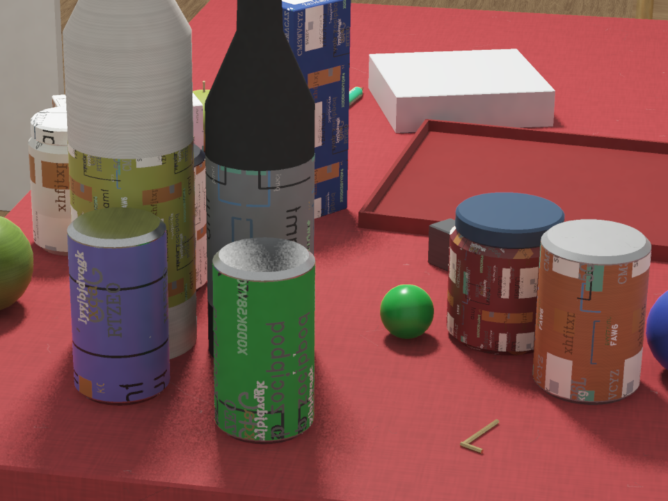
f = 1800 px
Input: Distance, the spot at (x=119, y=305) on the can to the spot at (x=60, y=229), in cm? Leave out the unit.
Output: 27.6
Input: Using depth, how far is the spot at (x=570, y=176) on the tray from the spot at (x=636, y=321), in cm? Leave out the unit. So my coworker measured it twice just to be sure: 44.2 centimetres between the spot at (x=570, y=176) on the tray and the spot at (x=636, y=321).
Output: 44.2
